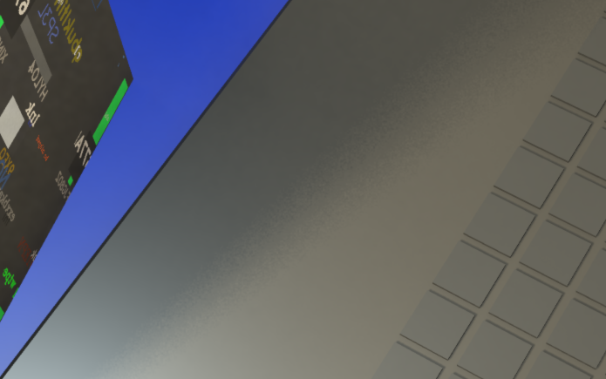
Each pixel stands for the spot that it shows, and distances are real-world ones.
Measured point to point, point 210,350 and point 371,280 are 5.2cm apart.
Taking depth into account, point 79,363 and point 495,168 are 13.8cm apart.
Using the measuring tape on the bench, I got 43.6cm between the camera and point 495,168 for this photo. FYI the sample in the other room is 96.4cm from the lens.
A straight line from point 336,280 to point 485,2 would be 11.2cm long.
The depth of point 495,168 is 43.6cm.
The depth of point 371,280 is 42.1cm.
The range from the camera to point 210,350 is 41.4cm.
